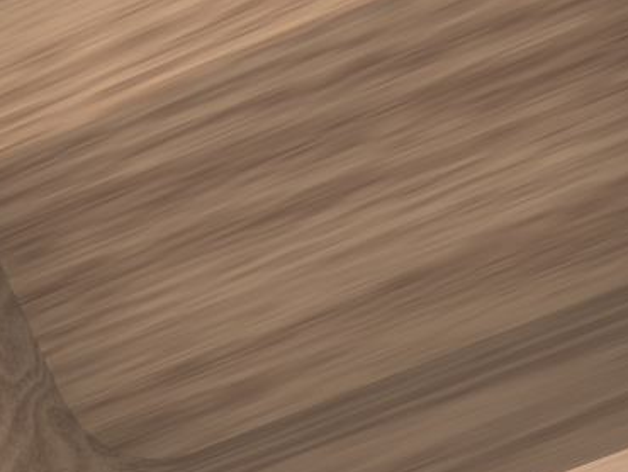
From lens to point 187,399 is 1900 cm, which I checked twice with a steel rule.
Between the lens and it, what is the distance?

It looks closer to 21.8 cm, so I'd double-check that 1900 cm.

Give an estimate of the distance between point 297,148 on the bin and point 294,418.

7.1 cm

